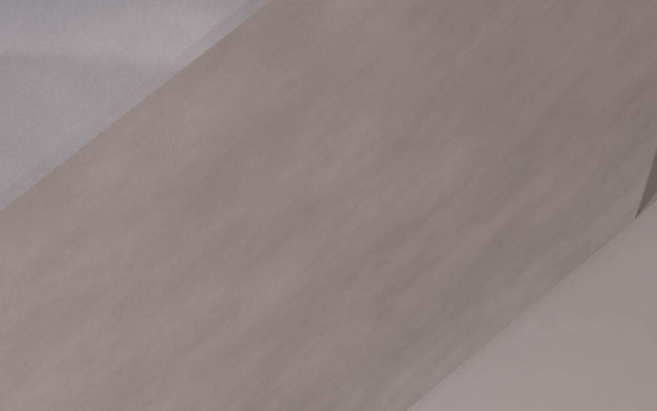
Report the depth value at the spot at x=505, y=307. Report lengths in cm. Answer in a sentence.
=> I'd estimate 107.9cm.
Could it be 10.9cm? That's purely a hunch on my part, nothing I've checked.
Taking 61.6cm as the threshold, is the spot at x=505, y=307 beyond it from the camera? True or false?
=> true
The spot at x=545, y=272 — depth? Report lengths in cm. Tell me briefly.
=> 107.8cm from the camera.
